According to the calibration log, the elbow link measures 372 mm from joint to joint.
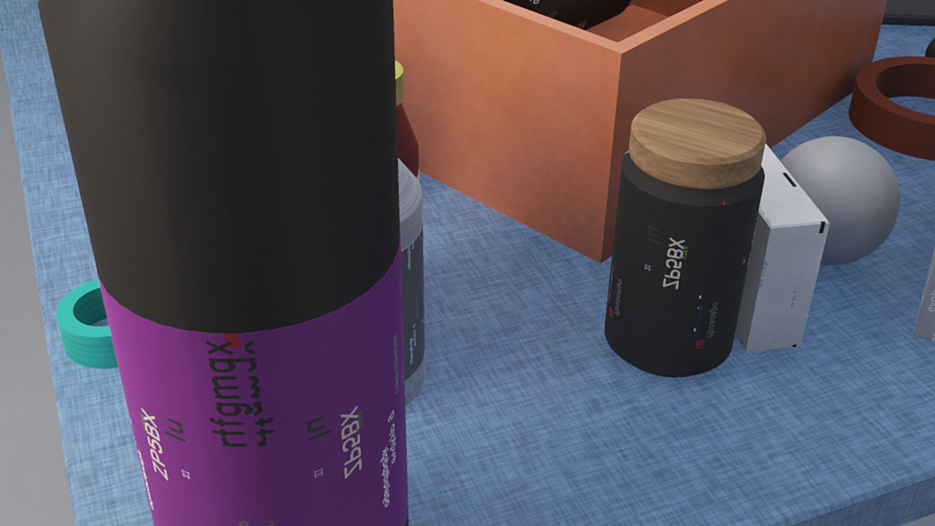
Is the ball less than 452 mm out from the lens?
No.

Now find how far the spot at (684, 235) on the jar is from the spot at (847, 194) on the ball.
129 mm.

